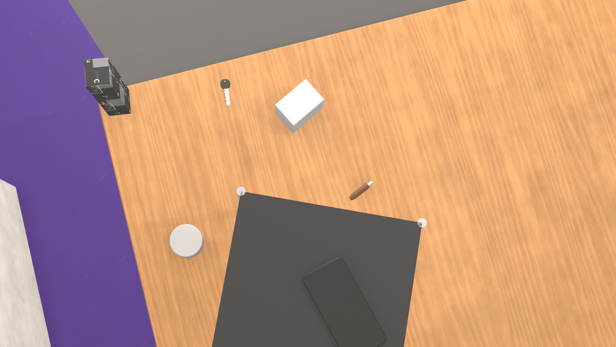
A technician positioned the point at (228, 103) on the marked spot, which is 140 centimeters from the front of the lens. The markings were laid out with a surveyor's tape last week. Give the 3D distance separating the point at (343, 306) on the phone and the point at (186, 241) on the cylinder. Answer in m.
I get 0.32 meters.

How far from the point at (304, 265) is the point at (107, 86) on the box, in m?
0.38 meters

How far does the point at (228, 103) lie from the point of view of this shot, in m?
The stated value is 1.4 meters.

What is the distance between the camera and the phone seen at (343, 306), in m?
It's 1.13 meters away.

